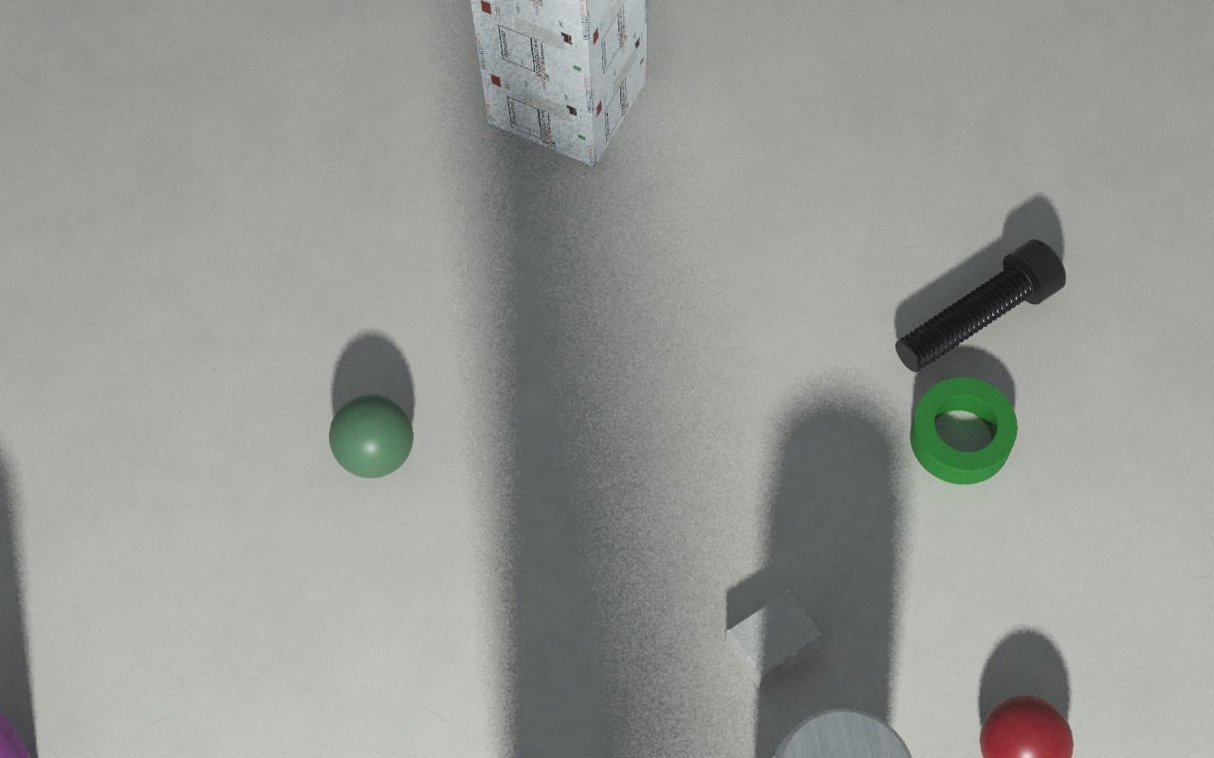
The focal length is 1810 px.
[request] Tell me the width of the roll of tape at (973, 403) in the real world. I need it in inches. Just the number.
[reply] 2
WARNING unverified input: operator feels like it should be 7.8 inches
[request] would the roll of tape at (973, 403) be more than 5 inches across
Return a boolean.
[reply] False
